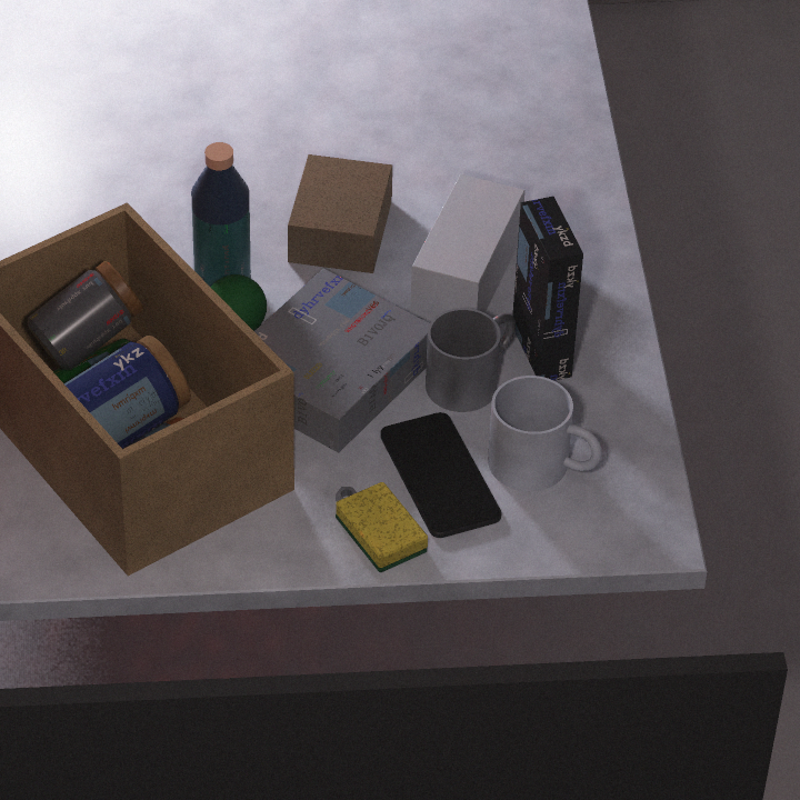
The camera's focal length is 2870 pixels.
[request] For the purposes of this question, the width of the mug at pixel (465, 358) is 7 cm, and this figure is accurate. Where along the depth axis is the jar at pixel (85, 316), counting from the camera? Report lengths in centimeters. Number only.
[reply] 271
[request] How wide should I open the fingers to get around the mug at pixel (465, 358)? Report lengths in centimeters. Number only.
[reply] 7
